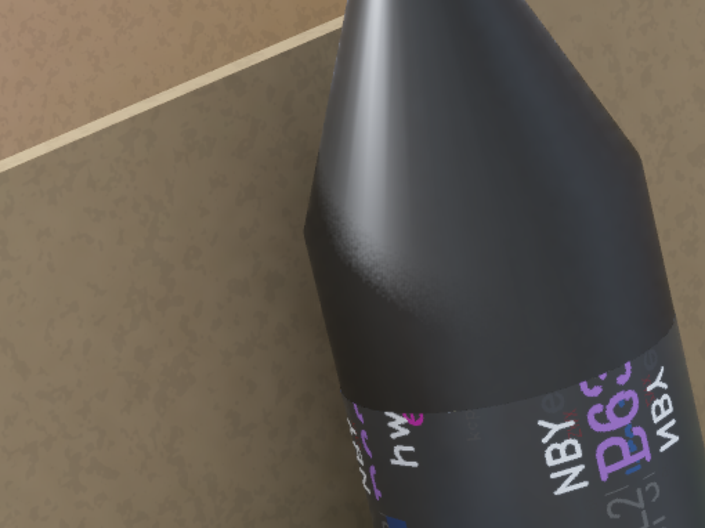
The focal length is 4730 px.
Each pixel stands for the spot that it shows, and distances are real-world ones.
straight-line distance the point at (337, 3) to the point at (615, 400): 56.6 cm
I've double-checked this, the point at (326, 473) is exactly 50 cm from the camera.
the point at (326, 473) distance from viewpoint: 50 cm
